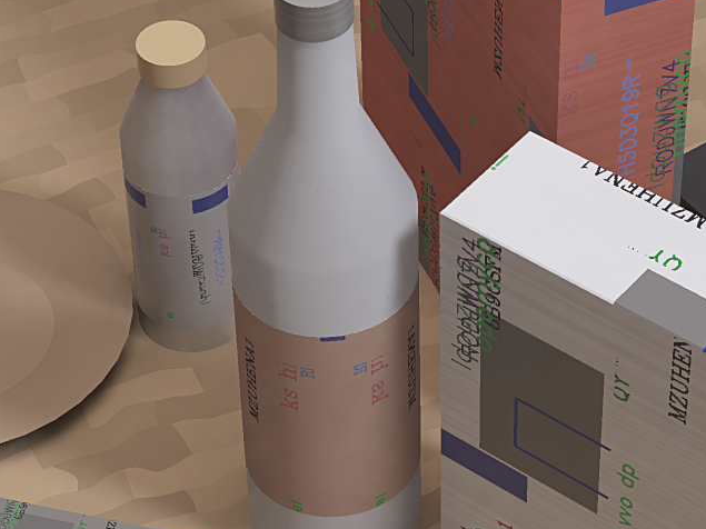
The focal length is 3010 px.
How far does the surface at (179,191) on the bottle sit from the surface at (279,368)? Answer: 14.1 centimetres
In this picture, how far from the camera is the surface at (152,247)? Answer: 135.4 centimetres
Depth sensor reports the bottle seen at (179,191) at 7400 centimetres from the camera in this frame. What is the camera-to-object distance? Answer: Roughly 132.5 centimetres. The 7400 centimetres figure must have the wrong number or unit.
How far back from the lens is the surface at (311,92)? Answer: 113.4 centimetres
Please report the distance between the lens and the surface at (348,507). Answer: 126.9 centimetres
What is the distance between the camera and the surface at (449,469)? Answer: 125.1 centimetres
